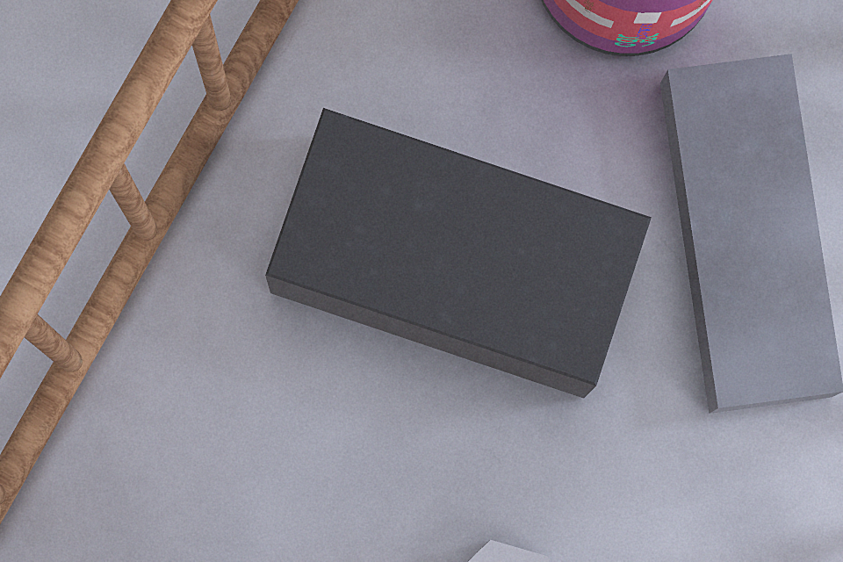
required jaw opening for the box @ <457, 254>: 62 mm
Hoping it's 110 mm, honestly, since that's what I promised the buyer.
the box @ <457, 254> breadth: 62 mm
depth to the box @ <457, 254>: 781 mm
